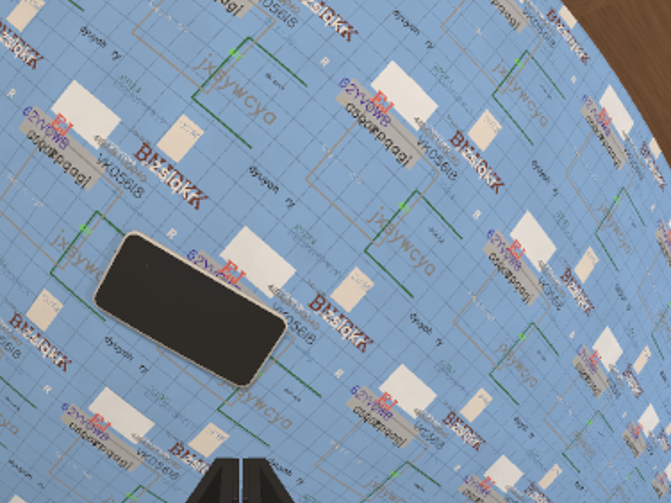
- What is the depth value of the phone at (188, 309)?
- The z-distance from the camera to the phone at (188, 309) is 0.321 m.
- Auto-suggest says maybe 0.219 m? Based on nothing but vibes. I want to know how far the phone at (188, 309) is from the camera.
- The camera depth at the phone at (188, 309) is 0.321 m.
